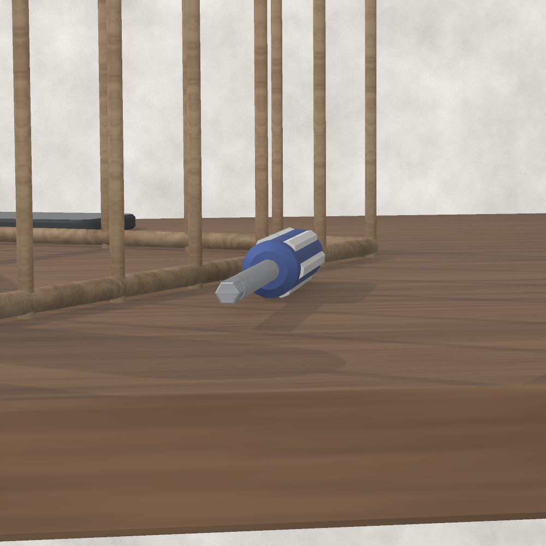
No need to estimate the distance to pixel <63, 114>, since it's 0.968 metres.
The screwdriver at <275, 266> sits 0.436 metres from the camera.
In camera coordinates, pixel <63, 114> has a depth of 0.968 metres.
